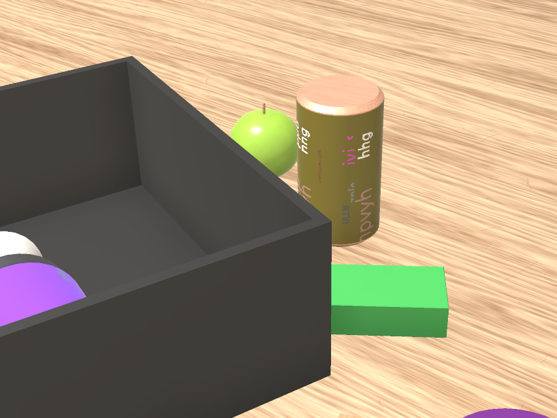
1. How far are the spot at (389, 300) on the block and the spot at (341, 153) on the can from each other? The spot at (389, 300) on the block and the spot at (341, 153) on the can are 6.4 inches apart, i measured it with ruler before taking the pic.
6.4 inches
